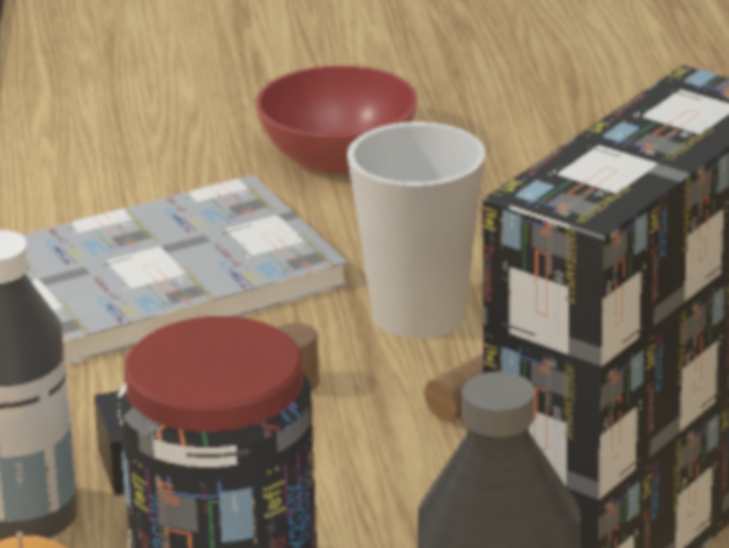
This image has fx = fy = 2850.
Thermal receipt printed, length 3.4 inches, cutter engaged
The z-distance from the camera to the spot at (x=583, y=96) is 74.3 inches.
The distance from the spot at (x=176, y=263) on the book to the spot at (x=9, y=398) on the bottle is 10.9 inches.
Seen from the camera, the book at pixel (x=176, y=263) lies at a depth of 65.8 inches.
